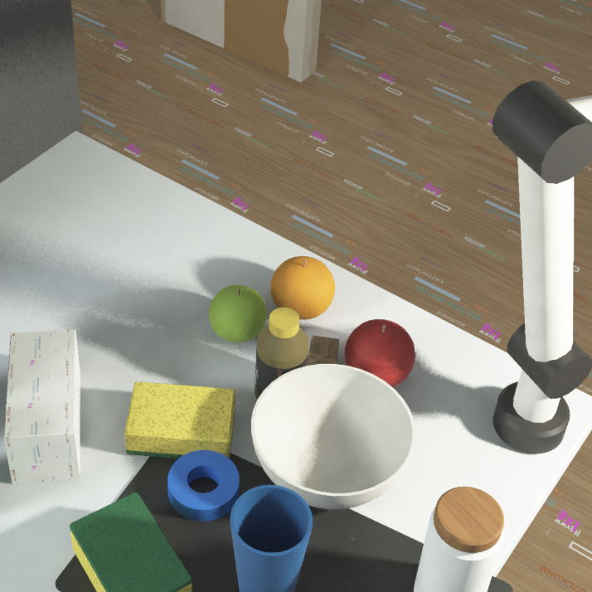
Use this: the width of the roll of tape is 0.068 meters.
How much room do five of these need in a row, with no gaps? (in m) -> 0.34 meters
